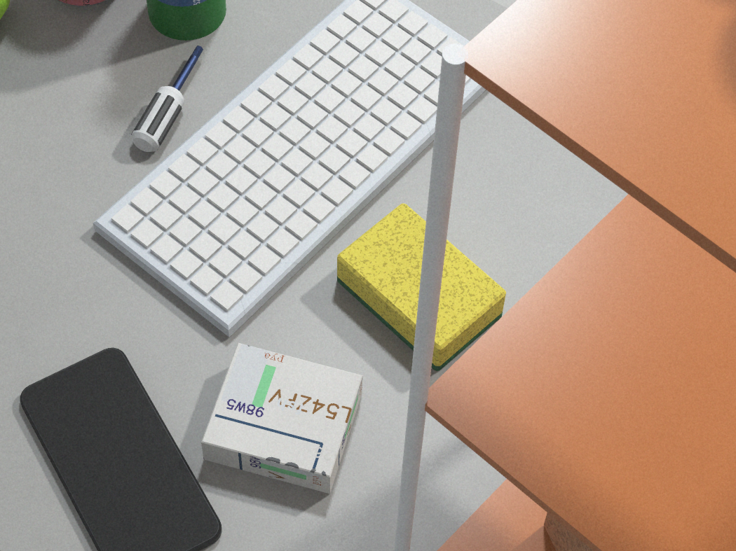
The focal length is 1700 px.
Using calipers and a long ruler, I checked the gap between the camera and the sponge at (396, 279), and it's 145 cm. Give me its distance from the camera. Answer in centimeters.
145
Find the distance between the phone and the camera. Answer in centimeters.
139.8
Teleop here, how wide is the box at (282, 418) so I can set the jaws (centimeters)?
11.3
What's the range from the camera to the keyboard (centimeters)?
153.8
